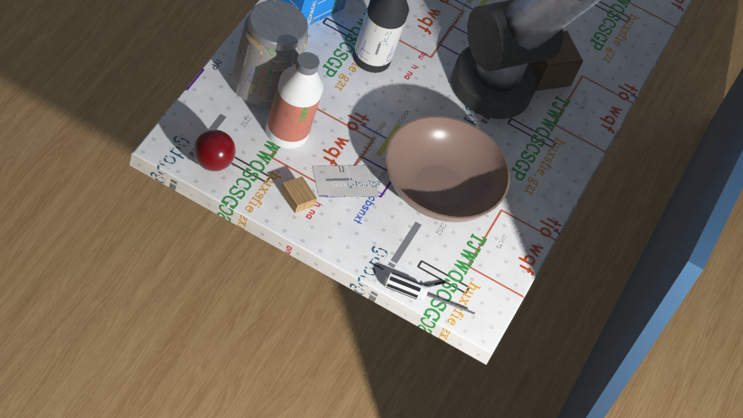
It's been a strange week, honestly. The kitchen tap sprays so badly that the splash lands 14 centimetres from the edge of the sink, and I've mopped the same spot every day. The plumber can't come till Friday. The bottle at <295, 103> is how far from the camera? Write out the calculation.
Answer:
Physical size ≈ 5.8 cm
Edges: (275, 93), (317, 106)
Size in the image = √((317 - 275)² + (106 - 93)²) = 44 px
Focal length ≈ 1760 px
Distance from the camera = focal length · physical size / size in the image = 1760 · 5.8 / 44 = 232.0 cm
